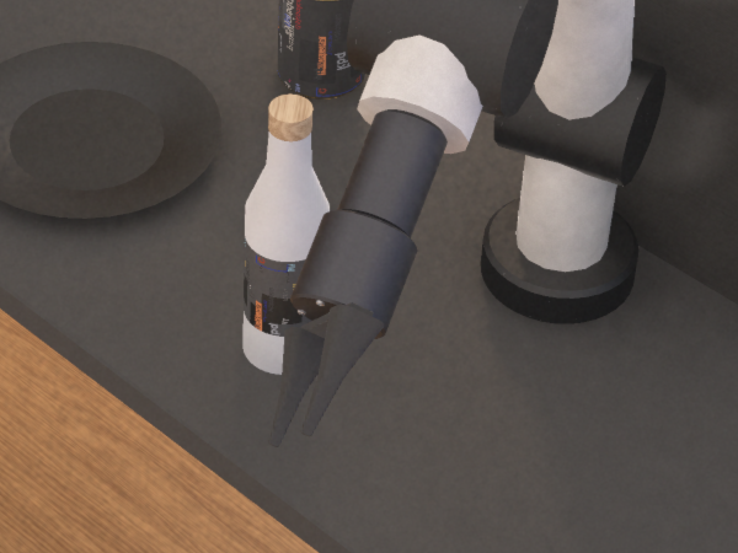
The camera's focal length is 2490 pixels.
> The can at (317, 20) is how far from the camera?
I'd say 200 centimetres.
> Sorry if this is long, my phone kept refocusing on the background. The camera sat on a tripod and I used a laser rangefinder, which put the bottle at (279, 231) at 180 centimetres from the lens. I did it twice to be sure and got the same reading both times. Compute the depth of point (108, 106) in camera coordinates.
211 centimetres.
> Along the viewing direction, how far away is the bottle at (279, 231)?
It's 180 centimetres away.
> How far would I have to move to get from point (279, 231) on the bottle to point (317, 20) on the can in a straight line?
I get 33 centimetres.
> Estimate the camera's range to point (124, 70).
It's 214 centimetres away.
